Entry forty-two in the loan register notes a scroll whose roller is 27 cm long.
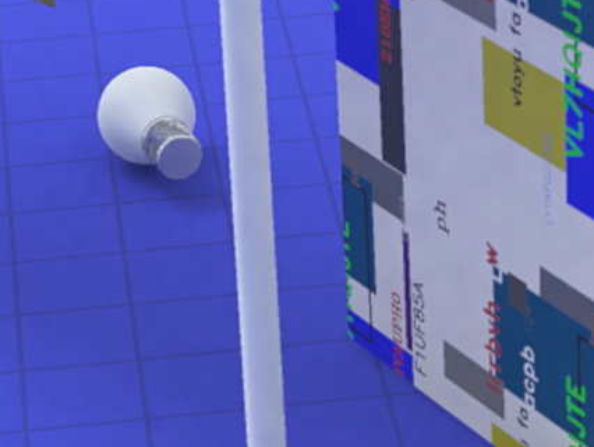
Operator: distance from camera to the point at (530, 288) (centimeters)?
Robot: 62.2 cm.
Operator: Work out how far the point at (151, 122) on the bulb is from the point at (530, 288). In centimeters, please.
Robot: 16.5 cm.
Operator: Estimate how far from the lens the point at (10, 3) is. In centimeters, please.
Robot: 87.4 cm.
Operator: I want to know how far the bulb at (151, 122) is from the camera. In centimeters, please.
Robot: 76.1 cm.
